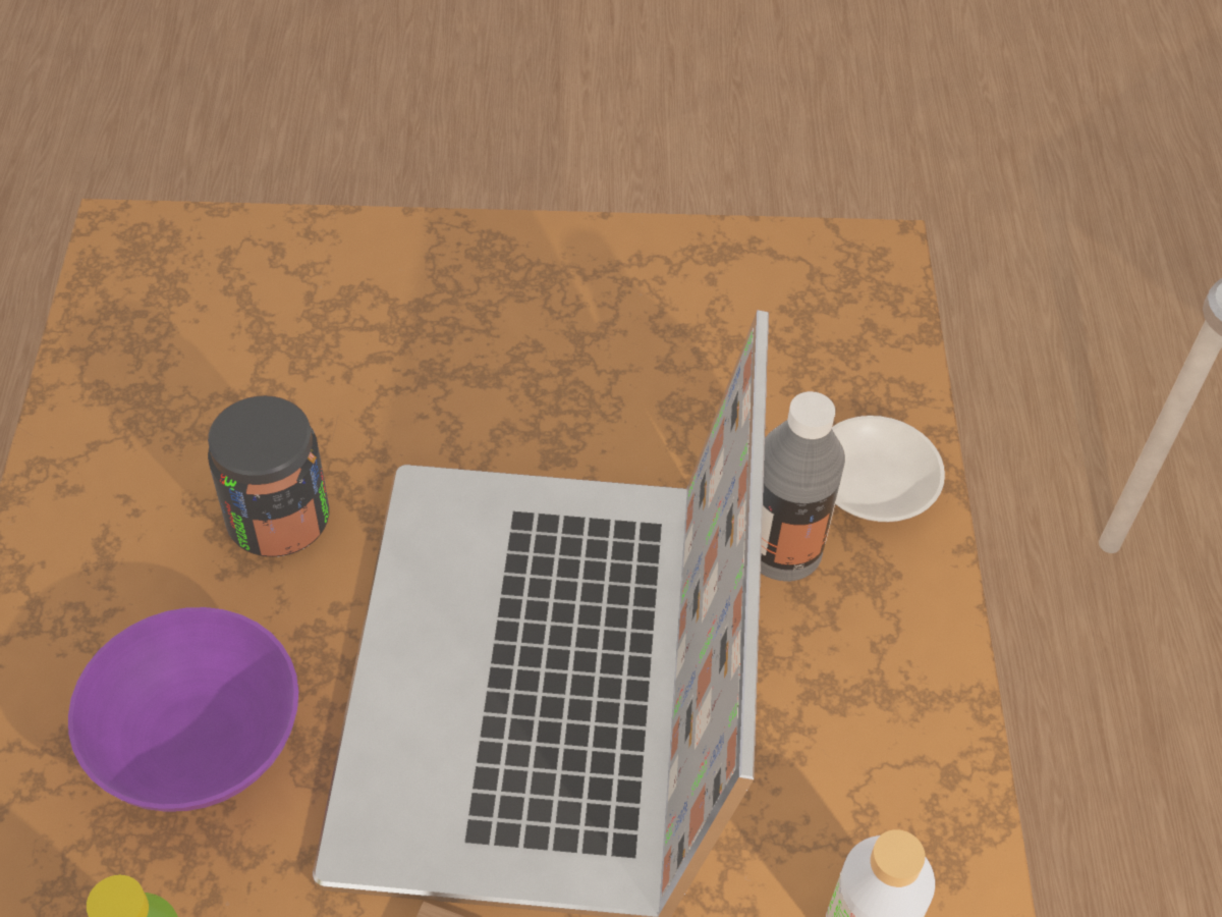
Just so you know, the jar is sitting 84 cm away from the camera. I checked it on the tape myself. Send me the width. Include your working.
Distance ≈ 84.0 cm (given)
Edges: (215, 486), (321, 465)
Span in pixels = √((321 - 215)² + (486 - 465)²) = 108 px
Focal length ≈ 1620 px
True span = distance × span in pixels / focal length = 84.0 × 108 / 1620 = 5.6 cm
